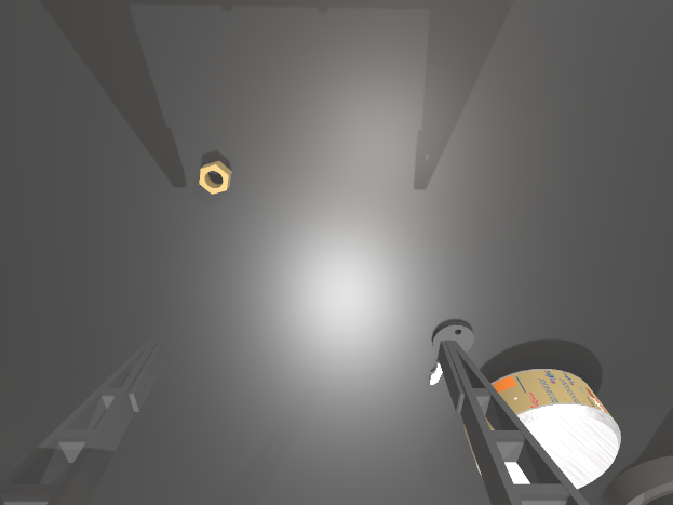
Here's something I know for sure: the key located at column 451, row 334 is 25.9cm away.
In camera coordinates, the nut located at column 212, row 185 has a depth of 20.8cm.
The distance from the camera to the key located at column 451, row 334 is 25.9cm.
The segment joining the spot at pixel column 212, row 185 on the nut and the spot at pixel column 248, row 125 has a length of 3.7cm.
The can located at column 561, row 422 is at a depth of 24.8cm.
